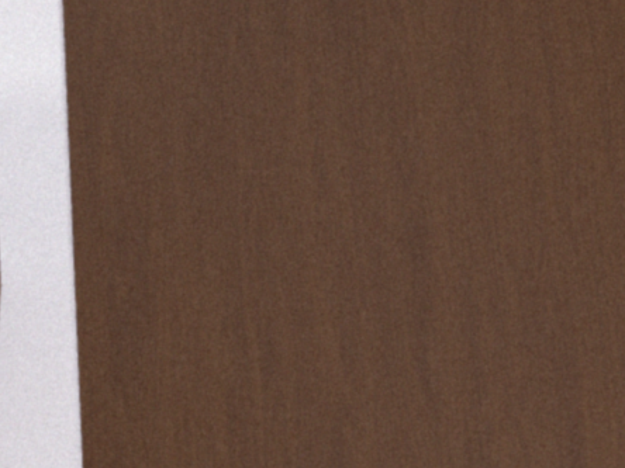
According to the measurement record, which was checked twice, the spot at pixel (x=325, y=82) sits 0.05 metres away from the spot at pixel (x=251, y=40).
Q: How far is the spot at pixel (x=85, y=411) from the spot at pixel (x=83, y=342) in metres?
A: 0.04
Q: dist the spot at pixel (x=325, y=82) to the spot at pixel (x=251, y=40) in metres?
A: 0.05
